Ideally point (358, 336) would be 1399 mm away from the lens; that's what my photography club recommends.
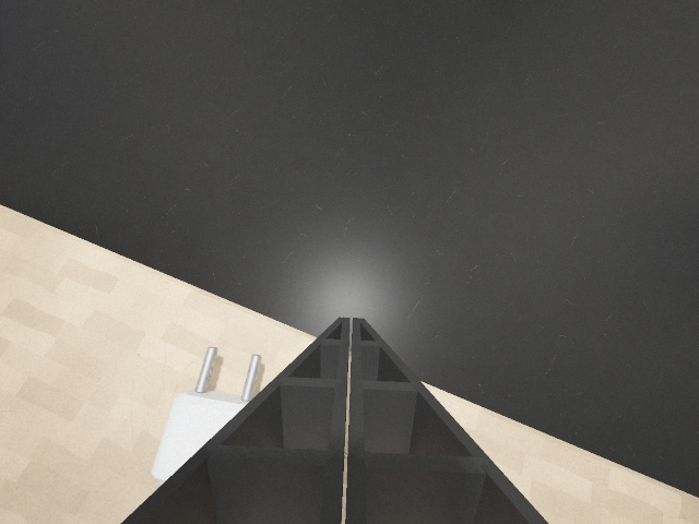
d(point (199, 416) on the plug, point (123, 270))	85 mm.
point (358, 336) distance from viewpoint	101 mm.
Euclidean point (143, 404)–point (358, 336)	103 mm.
